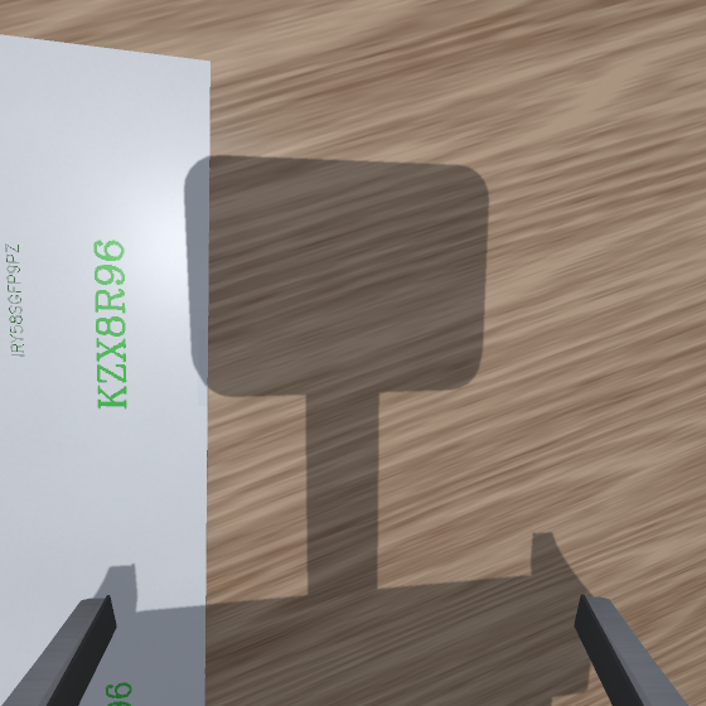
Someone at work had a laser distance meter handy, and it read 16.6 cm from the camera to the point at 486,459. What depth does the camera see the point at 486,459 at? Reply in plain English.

Along the camera's viewing axis, the point at 486,459 is 16.6 cm out.

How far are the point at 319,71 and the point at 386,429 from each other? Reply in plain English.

In the real scene, the point at 319,71 and the point at 386,429 are separated by 10.4 cm, point to point.

